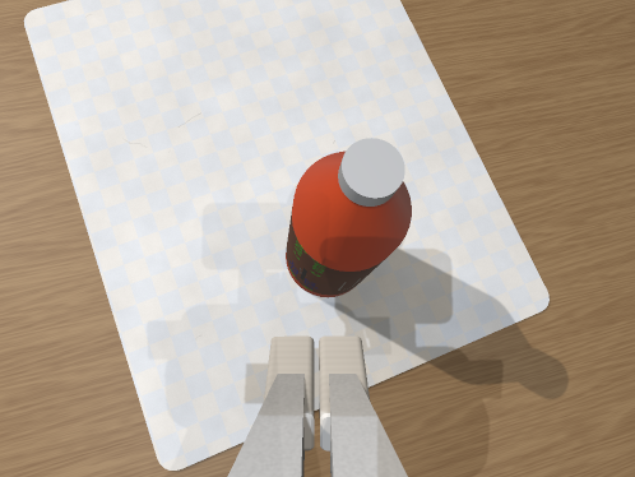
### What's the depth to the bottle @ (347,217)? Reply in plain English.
It's 263 millimetres away.

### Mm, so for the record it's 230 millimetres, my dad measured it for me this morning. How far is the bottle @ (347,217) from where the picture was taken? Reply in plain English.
I'll go with the given 230 millimetres.

